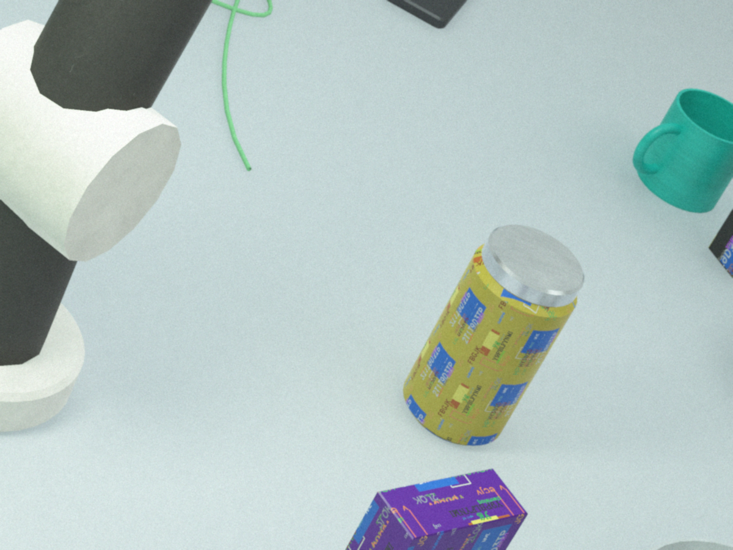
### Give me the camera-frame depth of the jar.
4.8 ft

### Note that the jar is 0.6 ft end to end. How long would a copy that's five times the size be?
3 ft

